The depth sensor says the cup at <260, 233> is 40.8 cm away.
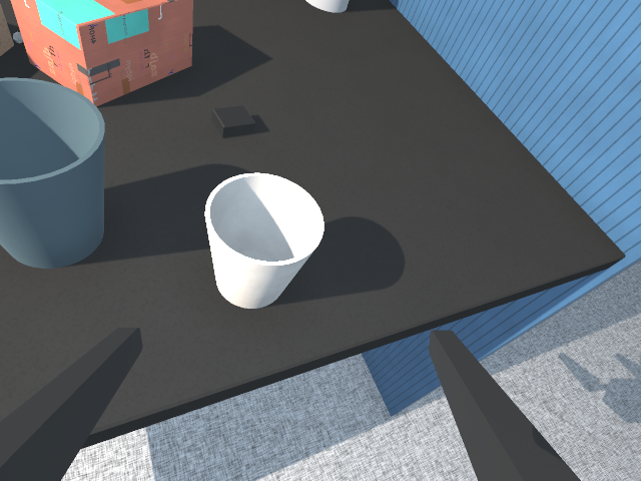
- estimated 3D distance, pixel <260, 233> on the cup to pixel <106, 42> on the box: 29 cm.
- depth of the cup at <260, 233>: 40.8 cm.
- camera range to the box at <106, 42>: 45.5 cm.
